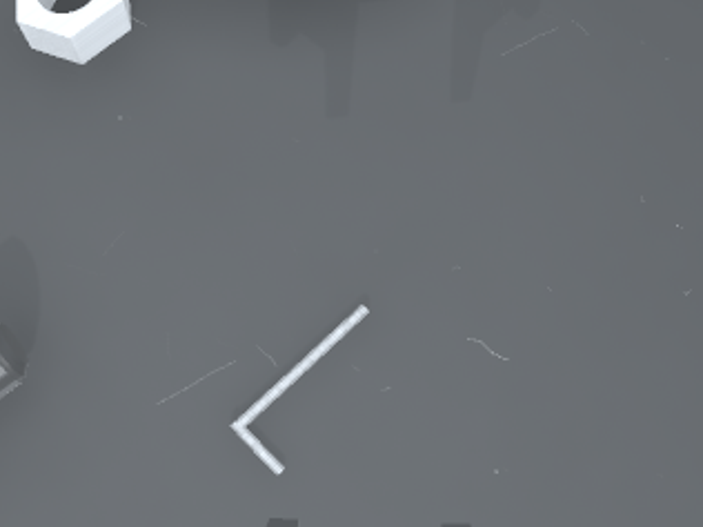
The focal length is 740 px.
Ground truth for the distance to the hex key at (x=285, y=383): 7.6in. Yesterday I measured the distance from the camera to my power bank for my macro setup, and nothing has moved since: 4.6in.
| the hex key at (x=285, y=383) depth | 7.6in |
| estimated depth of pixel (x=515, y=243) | 8.3in |
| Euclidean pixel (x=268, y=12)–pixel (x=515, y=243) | 4.1in |
